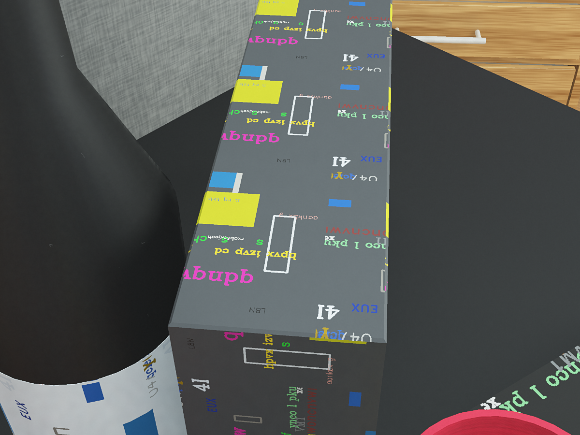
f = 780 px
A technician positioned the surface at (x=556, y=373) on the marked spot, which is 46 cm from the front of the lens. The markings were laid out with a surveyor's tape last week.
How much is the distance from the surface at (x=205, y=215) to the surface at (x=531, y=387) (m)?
0.268
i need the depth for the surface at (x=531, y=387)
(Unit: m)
0.453
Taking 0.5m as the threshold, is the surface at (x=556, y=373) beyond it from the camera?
Nope
